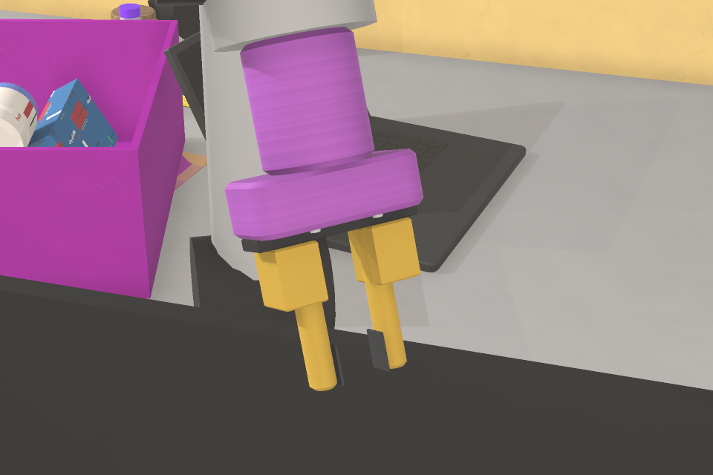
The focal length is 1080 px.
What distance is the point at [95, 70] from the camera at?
55.6 in
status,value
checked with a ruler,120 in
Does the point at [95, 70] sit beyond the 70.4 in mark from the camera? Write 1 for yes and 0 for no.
1
